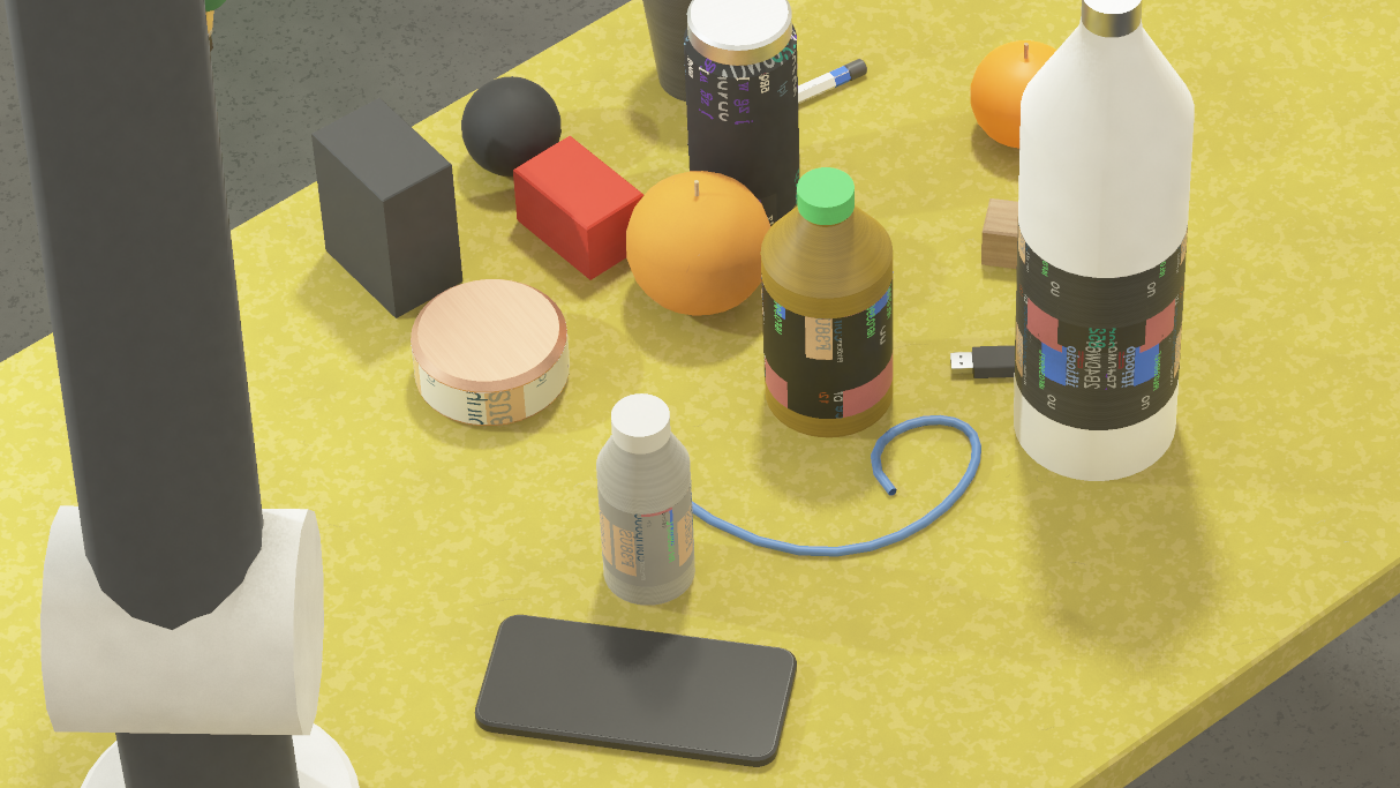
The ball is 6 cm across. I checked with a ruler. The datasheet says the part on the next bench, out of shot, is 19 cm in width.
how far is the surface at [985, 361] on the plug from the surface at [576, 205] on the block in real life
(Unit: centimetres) 26 cm
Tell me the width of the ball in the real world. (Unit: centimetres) 6 cm
